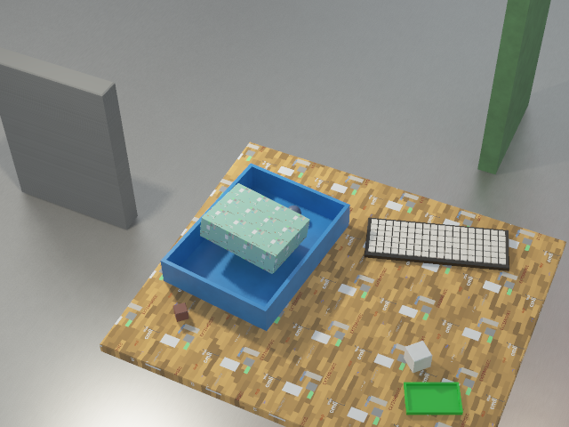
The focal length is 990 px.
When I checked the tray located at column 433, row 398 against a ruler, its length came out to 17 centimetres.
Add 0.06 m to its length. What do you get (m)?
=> 0.23 m
